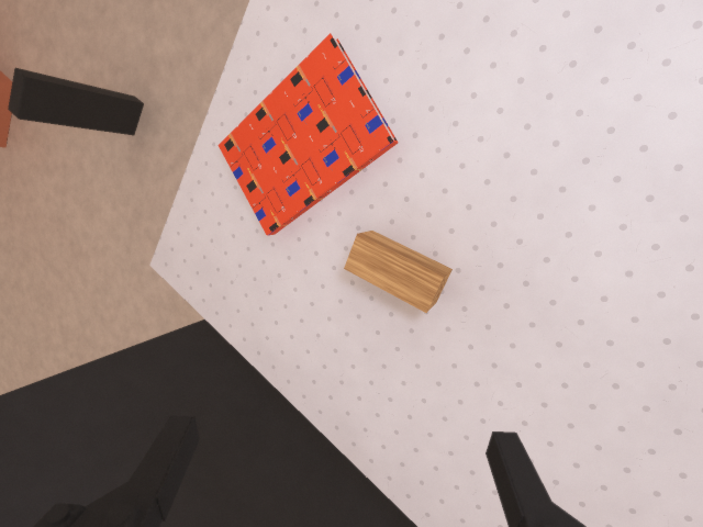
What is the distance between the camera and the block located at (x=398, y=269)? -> 42.3 centimeters
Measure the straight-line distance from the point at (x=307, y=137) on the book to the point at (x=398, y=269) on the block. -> 19.9 centimeters
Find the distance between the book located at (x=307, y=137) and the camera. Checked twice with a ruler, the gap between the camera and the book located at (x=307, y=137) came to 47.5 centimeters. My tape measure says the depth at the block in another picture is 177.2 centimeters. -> 47.5 centimeters
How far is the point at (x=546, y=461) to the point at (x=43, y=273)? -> 276.4 centimeters
